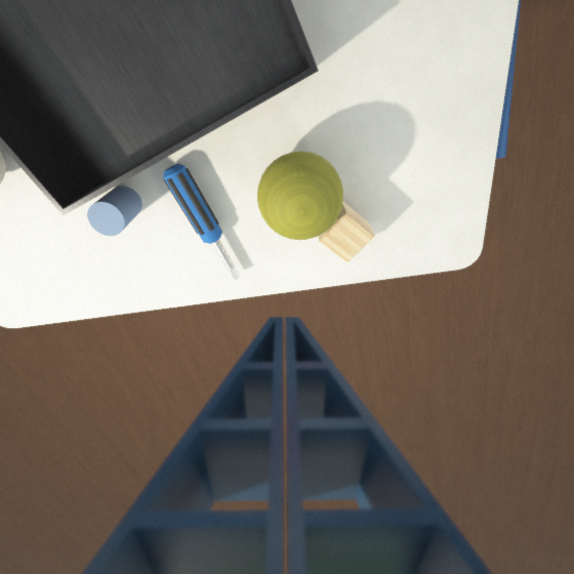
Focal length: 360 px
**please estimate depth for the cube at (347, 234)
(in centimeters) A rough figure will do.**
25cm.

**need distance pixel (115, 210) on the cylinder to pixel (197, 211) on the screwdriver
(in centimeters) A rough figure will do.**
5cm.

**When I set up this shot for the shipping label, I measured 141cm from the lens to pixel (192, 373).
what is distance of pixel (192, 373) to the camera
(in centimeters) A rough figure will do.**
141cm.

